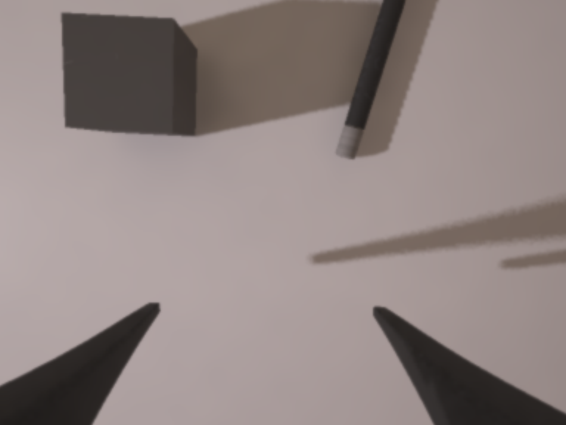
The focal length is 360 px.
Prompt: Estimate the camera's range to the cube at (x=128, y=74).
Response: Roughly 4.9 inches.

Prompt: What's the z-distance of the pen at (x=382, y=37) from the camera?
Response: Roughly 6 inches.

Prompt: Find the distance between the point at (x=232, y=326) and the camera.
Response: Roughly 7.2 inches.

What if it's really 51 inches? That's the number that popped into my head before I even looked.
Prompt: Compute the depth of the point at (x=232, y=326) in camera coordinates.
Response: Roughly 7.2 inches.

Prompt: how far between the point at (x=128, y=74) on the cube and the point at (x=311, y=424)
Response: Roughly 7.4 inches.

